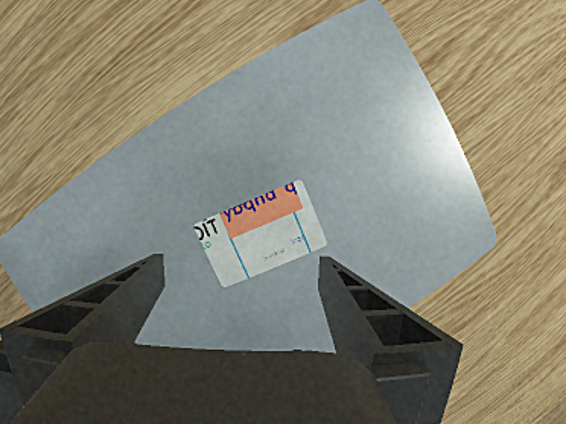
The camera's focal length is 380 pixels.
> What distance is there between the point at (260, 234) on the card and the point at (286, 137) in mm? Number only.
73
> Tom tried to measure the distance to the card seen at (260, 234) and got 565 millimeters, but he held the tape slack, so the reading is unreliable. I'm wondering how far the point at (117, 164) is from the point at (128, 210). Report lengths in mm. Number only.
35
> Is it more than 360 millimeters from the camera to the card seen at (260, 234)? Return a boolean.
False
